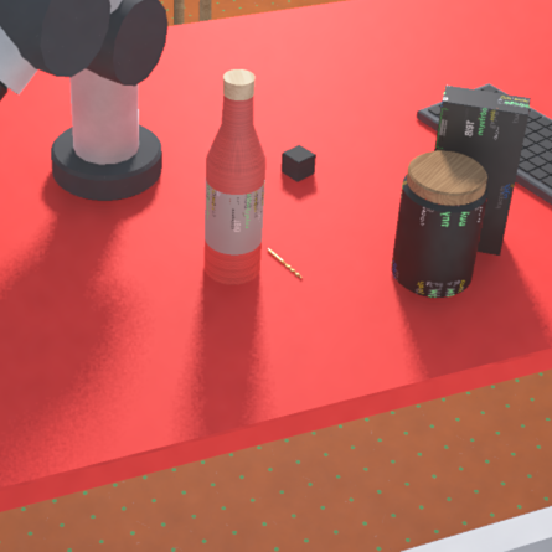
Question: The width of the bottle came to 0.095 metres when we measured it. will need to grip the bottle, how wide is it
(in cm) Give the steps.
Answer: Actual size = 9.5 cm, as given
So the width is 9.5 cm.
